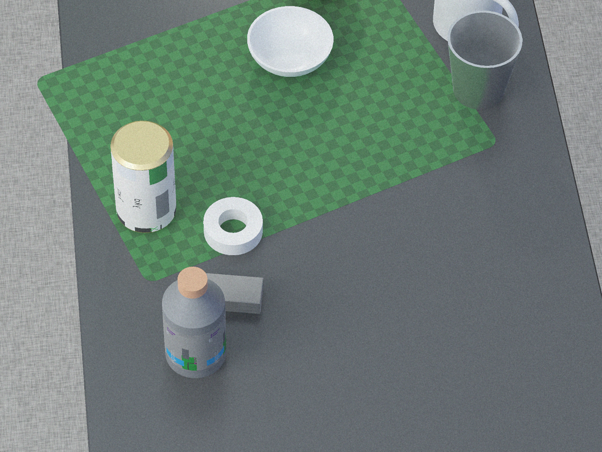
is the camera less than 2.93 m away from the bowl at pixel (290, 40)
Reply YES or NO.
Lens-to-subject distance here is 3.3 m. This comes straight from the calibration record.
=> NO.
